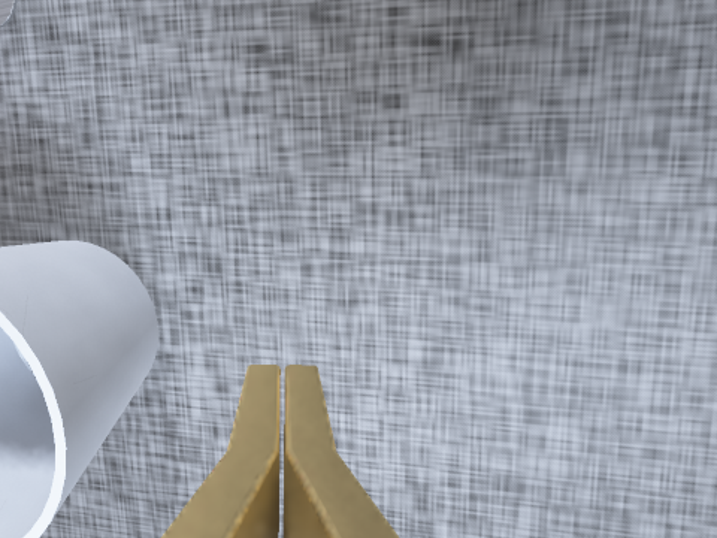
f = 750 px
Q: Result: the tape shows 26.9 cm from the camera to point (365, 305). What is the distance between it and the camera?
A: 26.9 cm.
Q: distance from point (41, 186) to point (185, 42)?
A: Approx. 8.2 cm.
